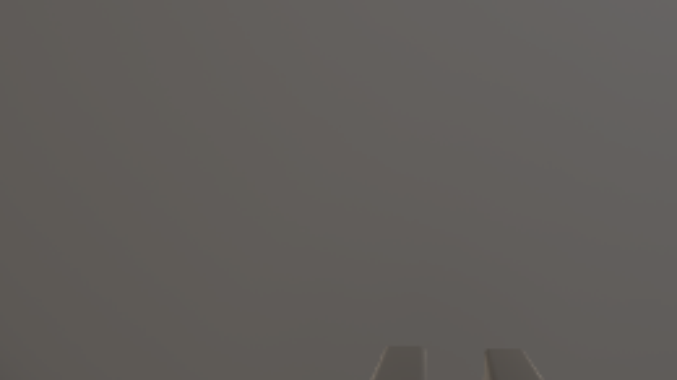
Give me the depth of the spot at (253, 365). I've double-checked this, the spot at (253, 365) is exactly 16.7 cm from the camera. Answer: 16.7 cm
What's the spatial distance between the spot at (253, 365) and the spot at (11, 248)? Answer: 5.5 cm
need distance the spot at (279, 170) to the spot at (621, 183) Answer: 7.7 cm
